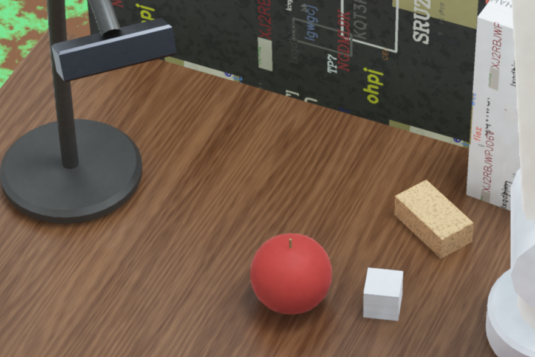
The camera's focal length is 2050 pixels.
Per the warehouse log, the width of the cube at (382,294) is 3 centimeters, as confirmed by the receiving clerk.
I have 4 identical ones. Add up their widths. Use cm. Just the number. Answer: 12
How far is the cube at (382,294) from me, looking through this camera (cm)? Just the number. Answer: 161
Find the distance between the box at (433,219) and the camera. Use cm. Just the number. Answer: 168
